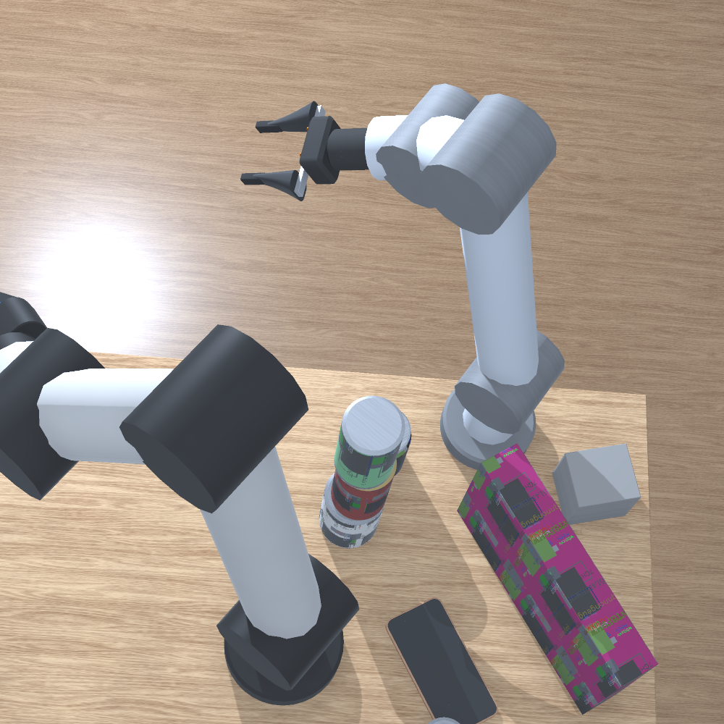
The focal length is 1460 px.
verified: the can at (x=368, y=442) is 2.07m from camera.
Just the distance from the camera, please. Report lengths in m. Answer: Based on your figure, 2.07m.
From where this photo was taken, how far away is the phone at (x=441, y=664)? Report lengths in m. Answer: It's 2.44m away.
